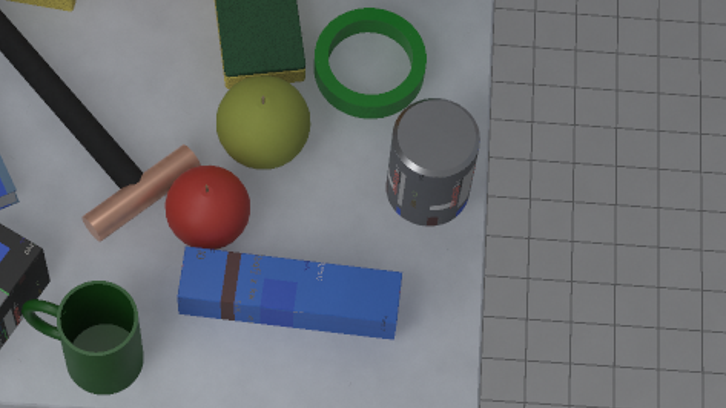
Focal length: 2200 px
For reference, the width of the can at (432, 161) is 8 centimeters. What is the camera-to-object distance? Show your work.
Physical size: about 8.0 cm, as given
Opposite edges: (390, 153), (472, 170)
Apparent size = sqrt((472 - 390)^2 + (170 - 153)^2) = 84 px
Depth = focal length * physical size / apparent size = 2200 * 8.0 / 84 = 209.5 cm
